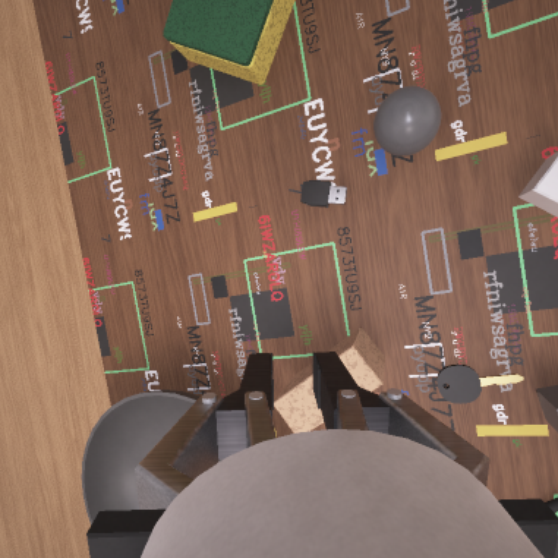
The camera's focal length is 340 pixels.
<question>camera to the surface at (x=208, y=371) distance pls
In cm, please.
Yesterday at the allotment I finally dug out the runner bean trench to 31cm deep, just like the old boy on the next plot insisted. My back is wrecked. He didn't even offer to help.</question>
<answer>30cm</answer>
